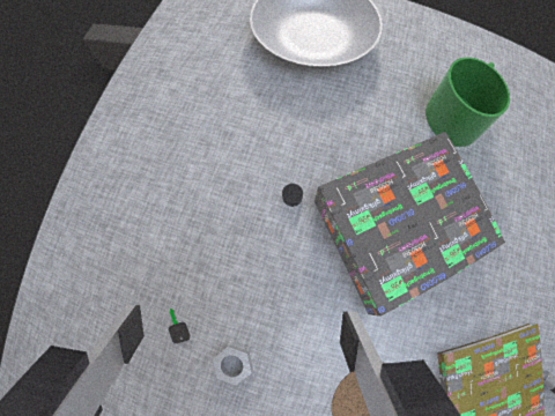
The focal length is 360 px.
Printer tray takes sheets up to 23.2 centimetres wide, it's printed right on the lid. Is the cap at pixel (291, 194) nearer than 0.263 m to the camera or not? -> No.
